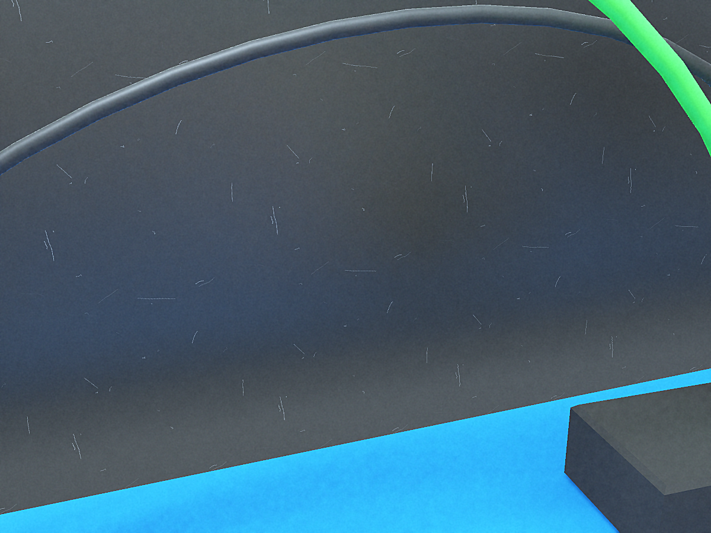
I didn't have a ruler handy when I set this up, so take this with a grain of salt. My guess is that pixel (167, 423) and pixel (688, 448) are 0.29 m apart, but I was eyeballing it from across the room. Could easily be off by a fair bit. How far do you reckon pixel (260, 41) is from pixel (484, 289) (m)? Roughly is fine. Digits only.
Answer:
0.23
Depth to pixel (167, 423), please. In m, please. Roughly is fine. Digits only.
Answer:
0.39
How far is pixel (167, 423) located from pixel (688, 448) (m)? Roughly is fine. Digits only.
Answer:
0.22
